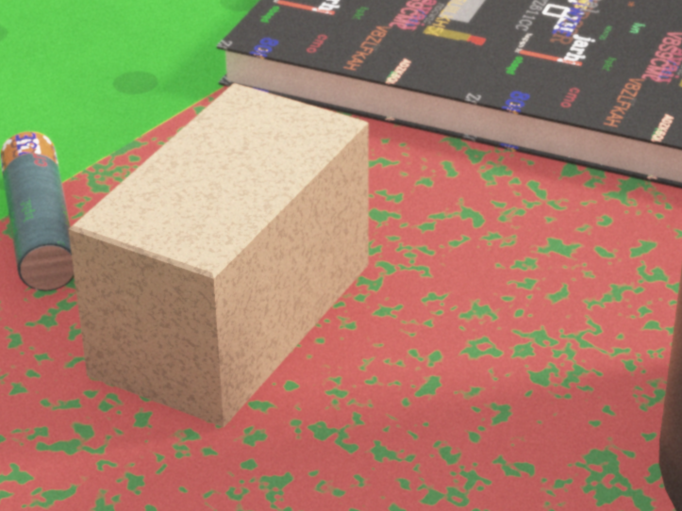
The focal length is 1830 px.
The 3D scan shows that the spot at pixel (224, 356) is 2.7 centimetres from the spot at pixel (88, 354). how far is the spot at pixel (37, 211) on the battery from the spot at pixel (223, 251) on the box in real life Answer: 5.7 centimetres
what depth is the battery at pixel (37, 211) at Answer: 32.1 centimetres
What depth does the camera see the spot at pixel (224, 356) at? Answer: 28.4 centimetres
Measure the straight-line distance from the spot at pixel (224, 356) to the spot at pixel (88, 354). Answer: 2.7 centimetres
